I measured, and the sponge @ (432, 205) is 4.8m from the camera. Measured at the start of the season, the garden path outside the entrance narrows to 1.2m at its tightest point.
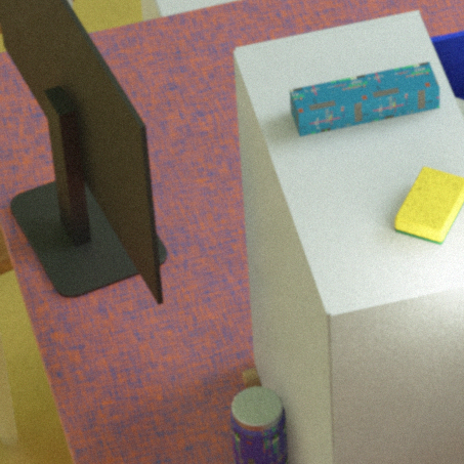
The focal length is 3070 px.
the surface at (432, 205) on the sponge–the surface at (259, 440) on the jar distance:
0.75m
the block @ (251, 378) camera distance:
5.62m
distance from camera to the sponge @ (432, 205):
4.8m
